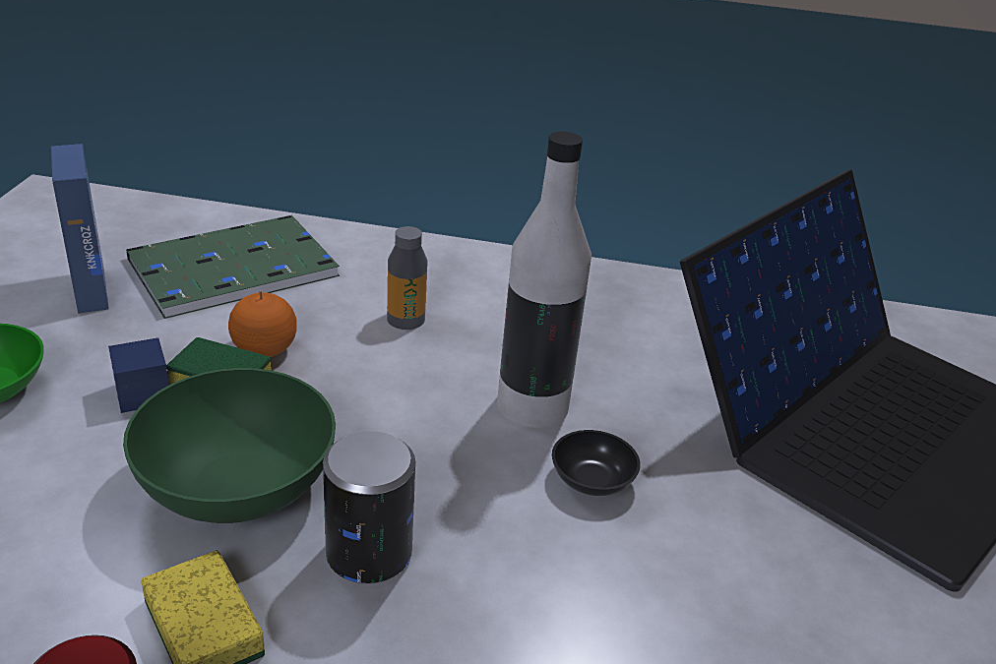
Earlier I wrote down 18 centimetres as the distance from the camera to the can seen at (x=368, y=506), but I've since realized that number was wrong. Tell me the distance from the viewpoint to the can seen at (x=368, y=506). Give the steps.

True size: about 7.1 cm
Opposite edges: (324, 507), (413, 507)
Size in pixels = 413 - 324 = 89 px
Focal length: about 980 px
Depth = focal length * true size / size in pixels = 980 * 7.1 / 89 = 78.2 cm
